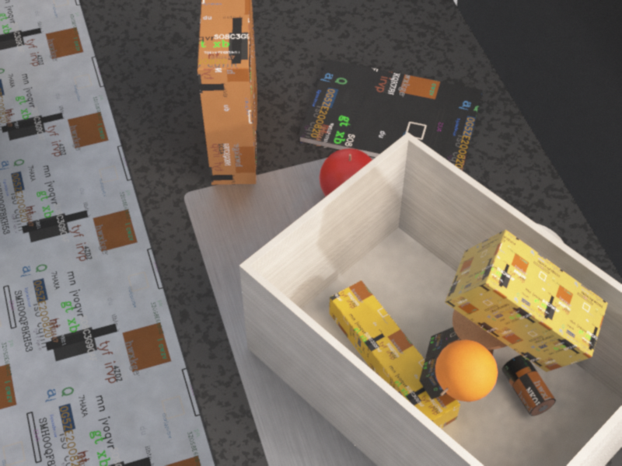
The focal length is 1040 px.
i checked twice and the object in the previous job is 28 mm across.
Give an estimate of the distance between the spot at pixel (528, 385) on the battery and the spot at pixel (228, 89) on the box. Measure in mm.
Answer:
Around 479 millimeters.
